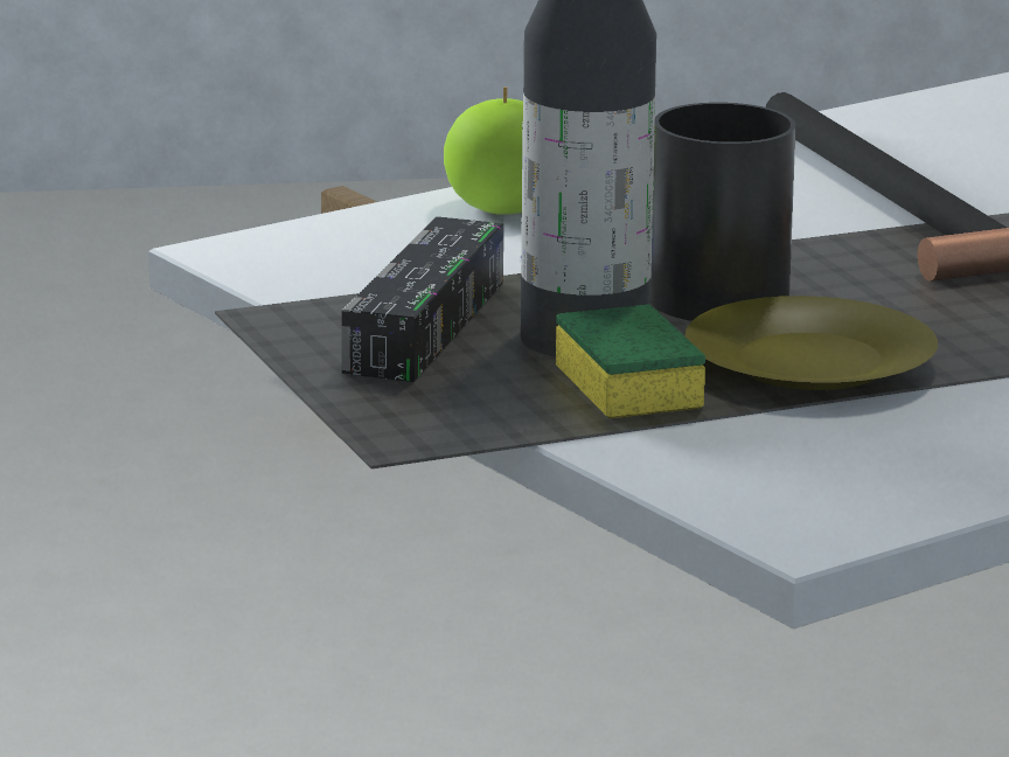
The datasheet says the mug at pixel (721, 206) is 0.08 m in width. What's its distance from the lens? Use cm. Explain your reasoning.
Real span = 8.0 cm (given)
Edges: (653, 210), (792, 213)
Apparent span = √((792 − 653)² + (213 − 210)²) = 139 px
Focal length ≈ 3880 px
Distance from the camera = focal length × real span / apparent span = 3880 × 8.0 / 139 = 223.3 cm
